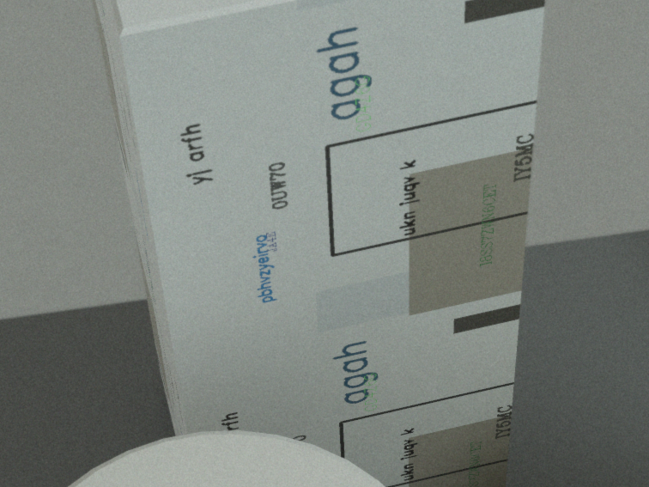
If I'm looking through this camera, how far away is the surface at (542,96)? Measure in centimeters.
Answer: 177.4 cm
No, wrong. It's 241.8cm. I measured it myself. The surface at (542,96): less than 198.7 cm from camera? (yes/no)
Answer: No
